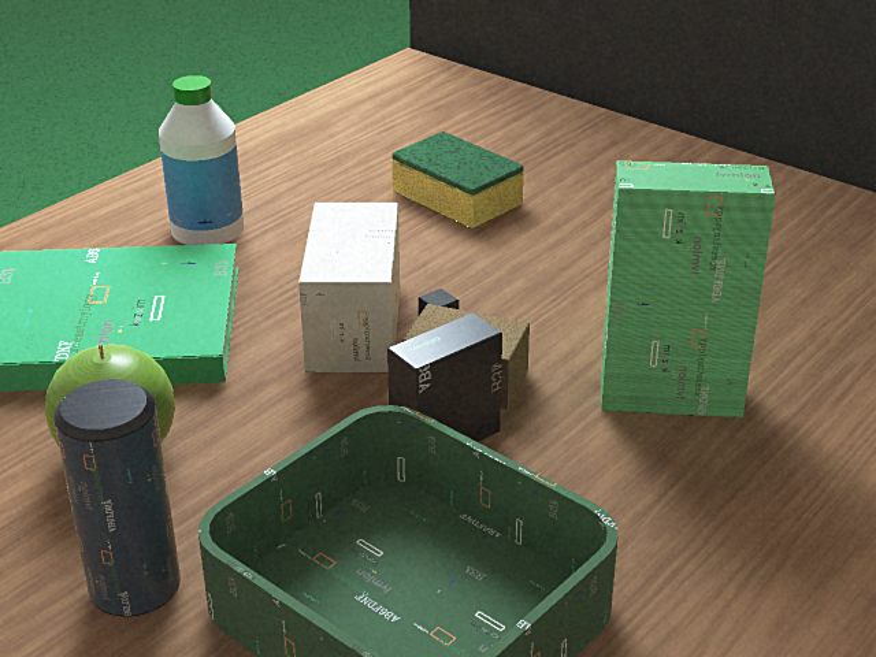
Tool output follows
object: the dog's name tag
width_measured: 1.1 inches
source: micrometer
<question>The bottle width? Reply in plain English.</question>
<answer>Close to 2.4 inches.</answer>
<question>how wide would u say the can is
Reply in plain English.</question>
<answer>The can: about 2 inches.</answer>
